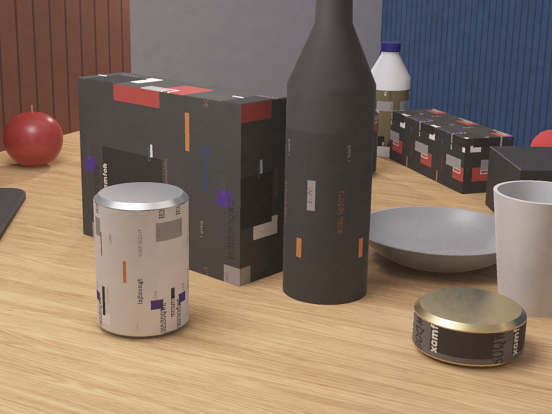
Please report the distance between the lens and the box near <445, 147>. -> 48.1 in
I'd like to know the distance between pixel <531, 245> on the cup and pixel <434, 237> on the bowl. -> 8.5 in
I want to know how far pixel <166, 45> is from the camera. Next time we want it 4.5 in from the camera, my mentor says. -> 166.3 in
